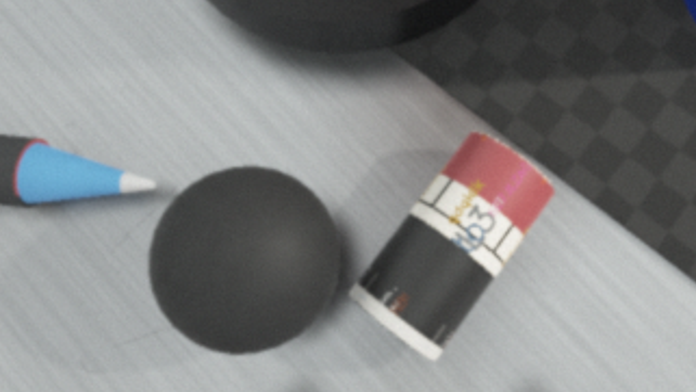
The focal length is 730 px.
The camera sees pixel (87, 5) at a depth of 21.3 cm.
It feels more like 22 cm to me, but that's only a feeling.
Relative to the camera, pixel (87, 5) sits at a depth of 21.3 cm.
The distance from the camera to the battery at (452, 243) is 16.6 cm.
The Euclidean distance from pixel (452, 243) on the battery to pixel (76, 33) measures 12.3 cm.
